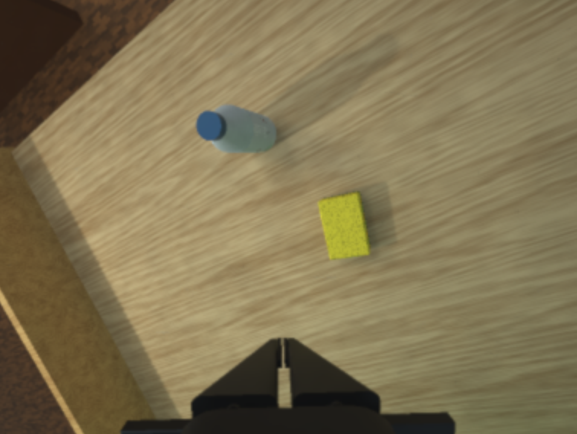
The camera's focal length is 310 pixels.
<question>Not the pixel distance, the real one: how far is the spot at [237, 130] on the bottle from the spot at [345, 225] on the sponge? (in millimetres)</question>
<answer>190</answer>
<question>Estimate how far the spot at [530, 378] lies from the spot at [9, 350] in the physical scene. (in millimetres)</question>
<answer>2681</answer>
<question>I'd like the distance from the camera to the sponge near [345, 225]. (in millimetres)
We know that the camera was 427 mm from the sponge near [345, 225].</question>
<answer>427</answer>
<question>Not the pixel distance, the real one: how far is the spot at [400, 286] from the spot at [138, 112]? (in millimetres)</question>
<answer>508</answer>
